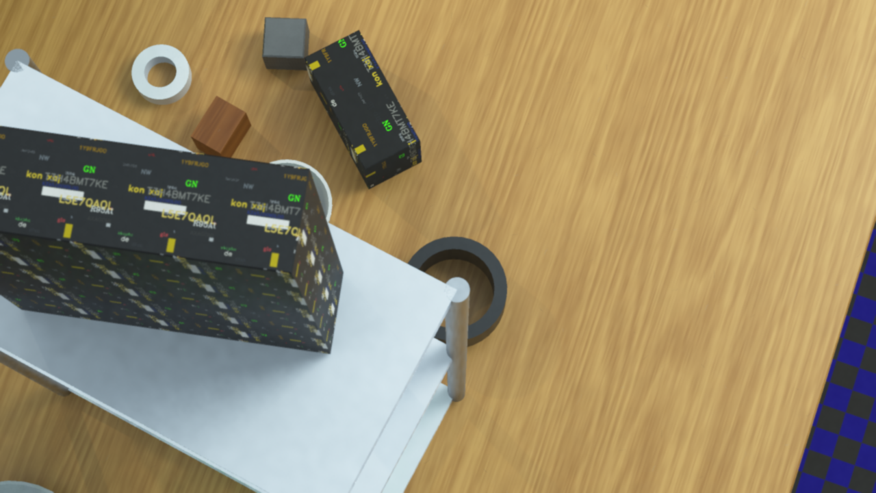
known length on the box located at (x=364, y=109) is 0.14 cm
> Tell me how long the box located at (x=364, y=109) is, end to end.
I think there's been a mix-up: it looks like 0.14 m, not 0.14 cm.
